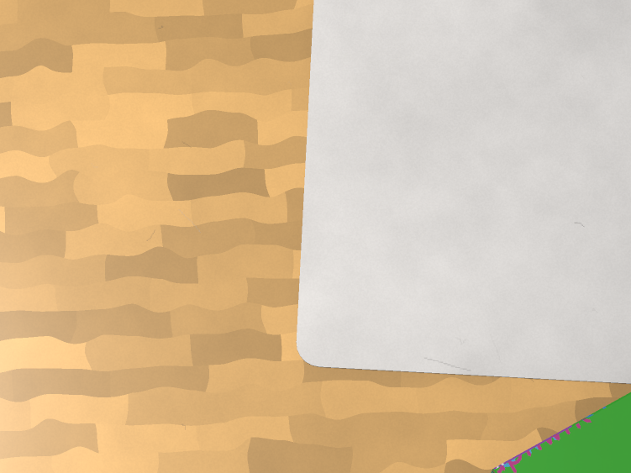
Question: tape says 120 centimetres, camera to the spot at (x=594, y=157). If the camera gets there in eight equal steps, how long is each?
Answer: 15 centimetres.

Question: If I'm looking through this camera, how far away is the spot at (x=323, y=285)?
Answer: Roughly 118.1 centimetres.

